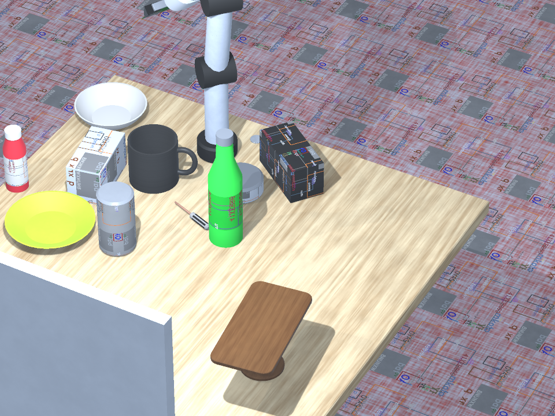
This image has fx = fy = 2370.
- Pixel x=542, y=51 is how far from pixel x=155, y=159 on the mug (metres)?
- 1.77 m
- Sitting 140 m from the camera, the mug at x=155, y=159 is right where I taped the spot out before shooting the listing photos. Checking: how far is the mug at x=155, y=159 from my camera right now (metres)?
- That 140 m doesn't fit this picture. I'd estimate 4.24 m.
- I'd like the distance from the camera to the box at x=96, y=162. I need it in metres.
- 4.24 m
